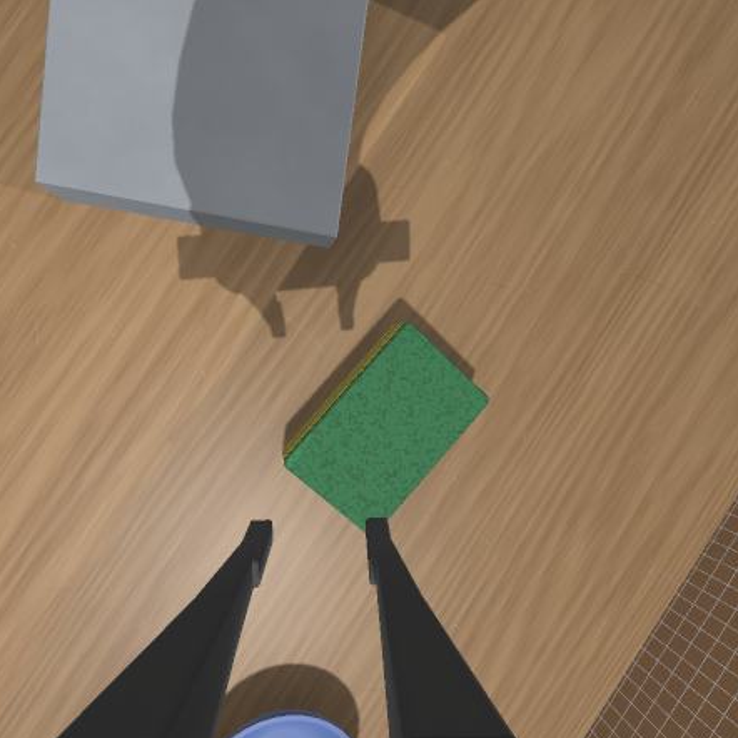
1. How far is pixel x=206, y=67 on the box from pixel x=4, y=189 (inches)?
4.6 in
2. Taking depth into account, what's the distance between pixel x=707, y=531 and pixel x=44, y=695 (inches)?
17.2 in
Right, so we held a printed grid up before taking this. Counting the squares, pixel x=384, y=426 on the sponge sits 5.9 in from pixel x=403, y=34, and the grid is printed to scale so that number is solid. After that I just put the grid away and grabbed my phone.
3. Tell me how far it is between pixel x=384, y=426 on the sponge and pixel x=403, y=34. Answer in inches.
5.9 in
